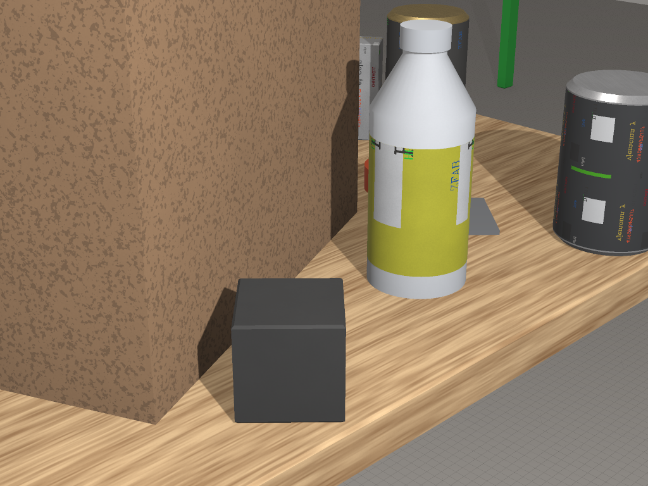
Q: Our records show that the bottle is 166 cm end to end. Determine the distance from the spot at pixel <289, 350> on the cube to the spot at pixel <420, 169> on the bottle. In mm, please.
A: 161 millimetres
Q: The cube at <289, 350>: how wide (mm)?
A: 54 millimetres
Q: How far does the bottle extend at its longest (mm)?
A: About 166 millimetres, going by the photo. Is 166 cm a typo?
